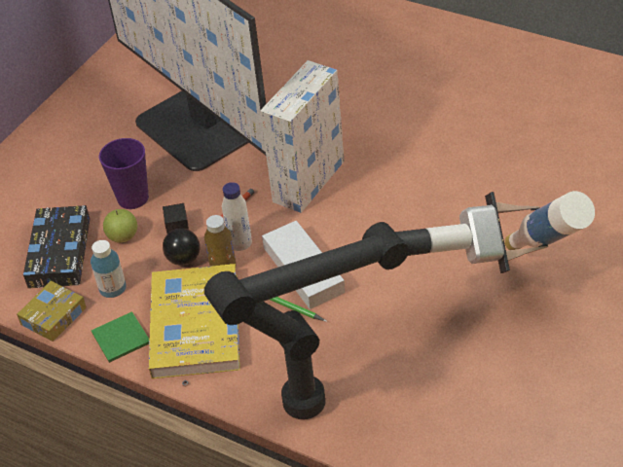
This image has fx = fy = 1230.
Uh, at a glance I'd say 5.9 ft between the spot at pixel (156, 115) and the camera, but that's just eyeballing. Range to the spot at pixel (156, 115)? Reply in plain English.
Around 8.1 ft.
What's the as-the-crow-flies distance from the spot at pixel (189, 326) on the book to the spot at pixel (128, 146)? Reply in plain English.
approx 1.3 ft
